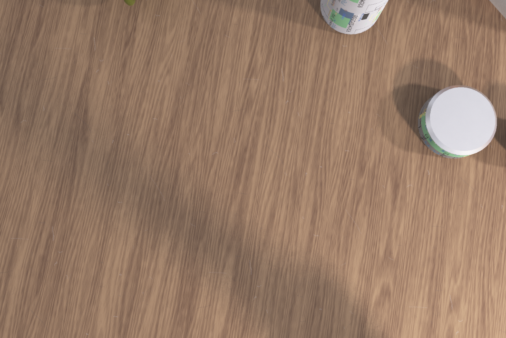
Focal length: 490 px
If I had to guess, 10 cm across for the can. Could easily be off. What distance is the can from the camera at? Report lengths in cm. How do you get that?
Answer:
Real size ≈ 8.9 cm
Edges: (422, 139), (491, 104)
Apparent size = √((491 − 422)² + (139 − 104)²) = 77 px
Depth = focal length × real size / apparent size = 490 × 8.9 / 77 = 56.6 cm
